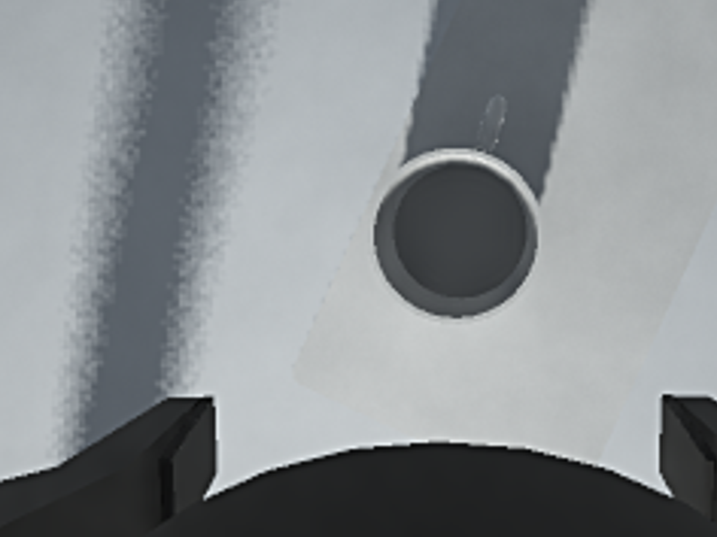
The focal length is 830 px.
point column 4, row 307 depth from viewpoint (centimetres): 58
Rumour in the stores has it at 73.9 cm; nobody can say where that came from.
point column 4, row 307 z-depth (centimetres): 58
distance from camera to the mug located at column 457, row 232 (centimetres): 52.8
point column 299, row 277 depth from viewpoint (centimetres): 55
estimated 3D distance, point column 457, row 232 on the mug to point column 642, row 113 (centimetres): 14
